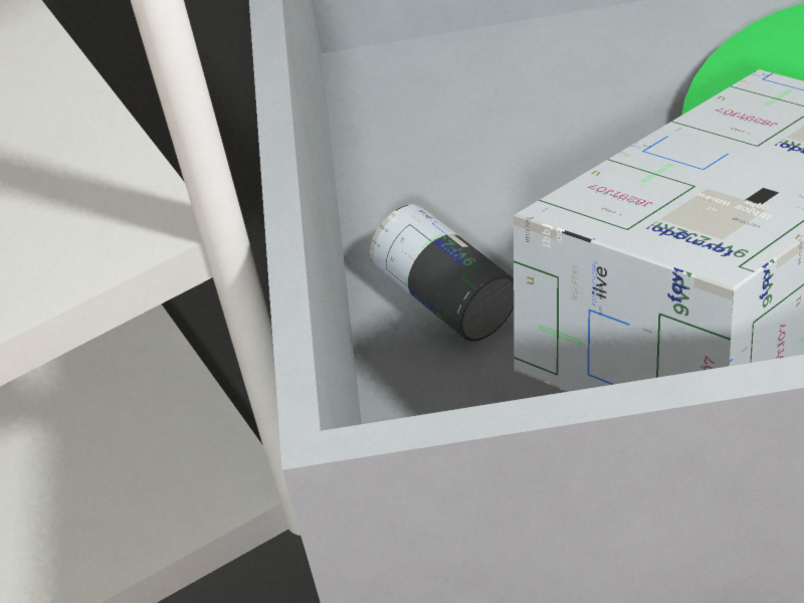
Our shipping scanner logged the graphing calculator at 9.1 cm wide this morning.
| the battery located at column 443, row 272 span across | 3.2 cm |
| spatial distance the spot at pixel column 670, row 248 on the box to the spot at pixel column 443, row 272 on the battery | 16.2 cm |
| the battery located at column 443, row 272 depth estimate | 80.5 cm |
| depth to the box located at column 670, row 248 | 66.1 cm |
